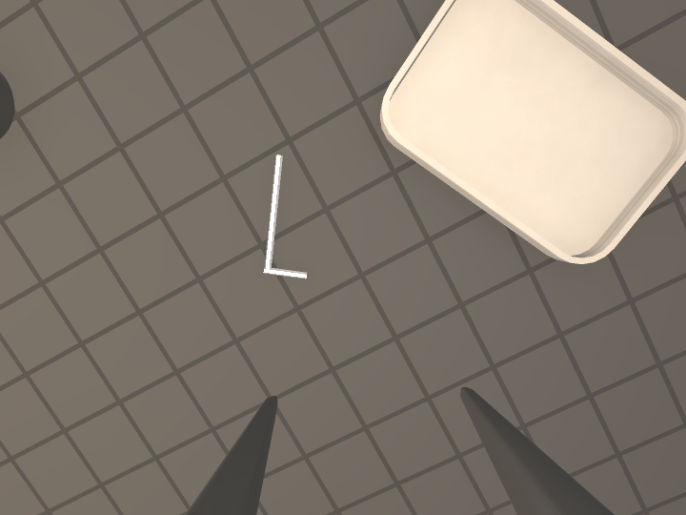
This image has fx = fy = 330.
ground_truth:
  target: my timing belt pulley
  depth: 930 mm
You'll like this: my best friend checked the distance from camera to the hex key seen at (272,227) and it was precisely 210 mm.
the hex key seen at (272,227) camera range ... 210 mm.
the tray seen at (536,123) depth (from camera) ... 198 mm.
